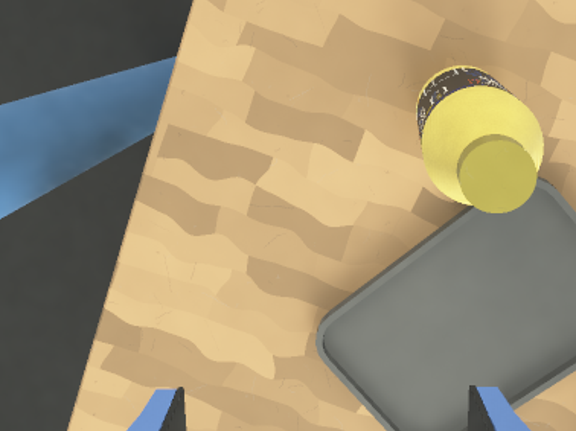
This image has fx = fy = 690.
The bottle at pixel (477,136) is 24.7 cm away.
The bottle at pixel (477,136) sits 24.7 cm from the camera.
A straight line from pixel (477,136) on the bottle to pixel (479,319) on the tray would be 18.5 cm long.
